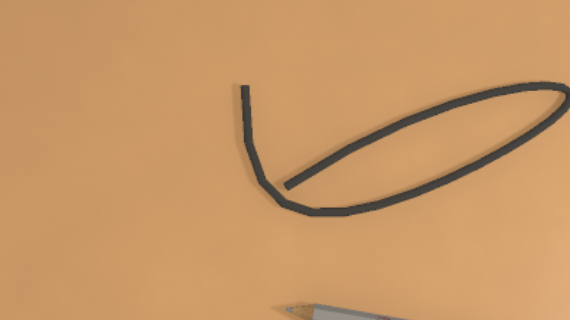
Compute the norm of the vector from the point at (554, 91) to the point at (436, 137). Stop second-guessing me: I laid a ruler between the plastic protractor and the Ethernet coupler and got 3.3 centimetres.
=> About 7.1 centimetres.
